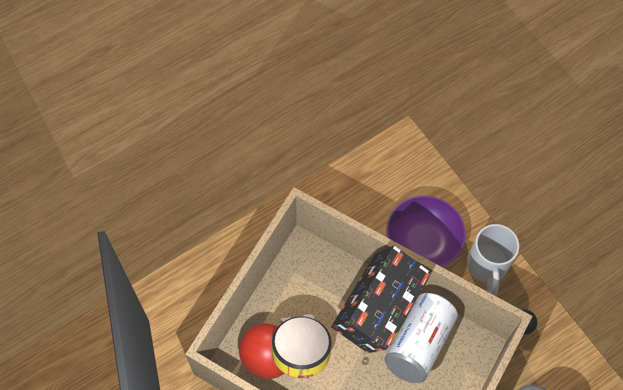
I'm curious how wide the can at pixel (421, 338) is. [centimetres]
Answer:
6 centimeters
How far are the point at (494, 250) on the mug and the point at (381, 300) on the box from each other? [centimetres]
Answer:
29 centimeters
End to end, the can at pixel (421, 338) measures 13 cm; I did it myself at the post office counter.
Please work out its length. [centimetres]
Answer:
13 centimeters
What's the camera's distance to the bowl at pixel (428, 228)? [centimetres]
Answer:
156 centimeters
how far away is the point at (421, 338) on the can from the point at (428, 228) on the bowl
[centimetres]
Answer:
24 centimeters
